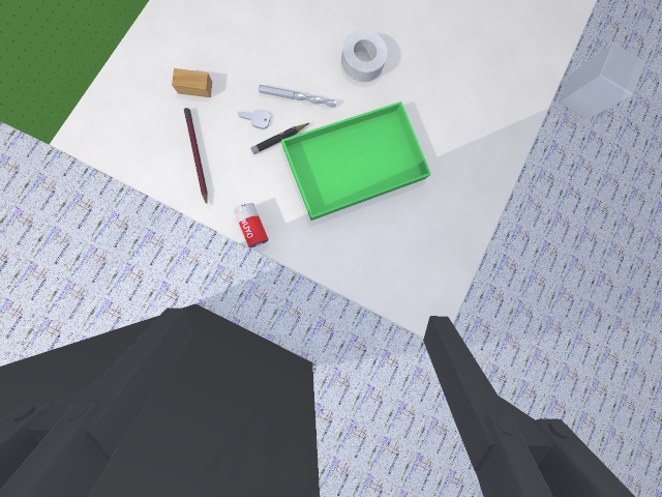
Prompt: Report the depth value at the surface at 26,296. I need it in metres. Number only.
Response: 1.07

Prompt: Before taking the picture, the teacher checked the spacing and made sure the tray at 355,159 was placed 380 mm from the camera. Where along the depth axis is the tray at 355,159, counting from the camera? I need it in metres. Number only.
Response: 0.38

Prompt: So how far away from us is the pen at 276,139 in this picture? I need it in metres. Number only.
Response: 0.365

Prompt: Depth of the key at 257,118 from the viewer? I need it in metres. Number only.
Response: 0.37

